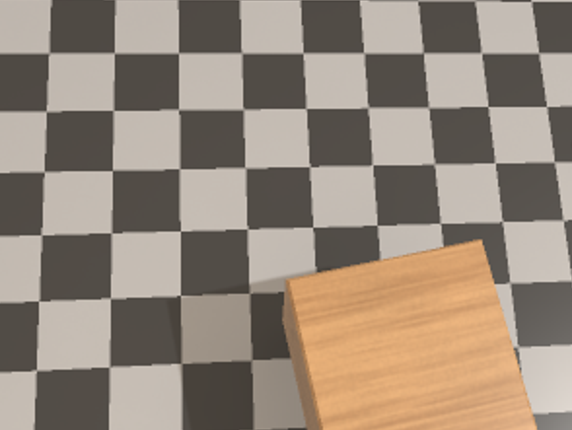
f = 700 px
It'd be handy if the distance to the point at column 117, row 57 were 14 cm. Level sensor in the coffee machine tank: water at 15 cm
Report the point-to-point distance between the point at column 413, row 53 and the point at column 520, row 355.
8 cm

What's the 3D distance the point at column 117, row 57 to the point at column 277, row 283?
6.8 cm

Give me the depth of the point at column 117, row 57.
17.8 cm

